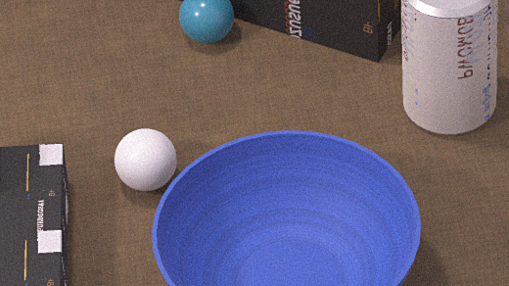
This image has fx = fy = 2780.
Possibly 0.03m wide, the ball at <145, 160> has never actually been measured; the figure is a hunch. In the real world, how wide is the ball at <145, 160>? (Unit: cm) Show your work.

Distance ≈ 189.9 cm
Edge pixels: (117, 173), (173, 146)
Apparent span = sqrt((173 - 117)^2 + (173 - 146)^2) = 62 px
Actual span = distance * apparent span / focal length = 189.9 * 62 / 2780 = 4.2 cm
